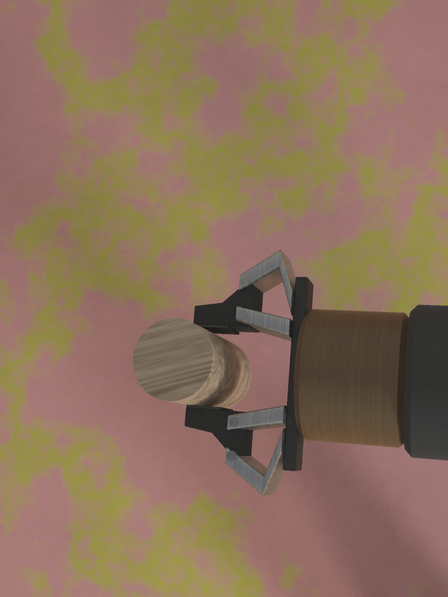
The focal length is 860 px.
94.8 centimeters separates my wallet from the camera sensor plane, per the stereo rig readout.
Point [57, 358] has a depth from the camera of 66.8 centimeters.
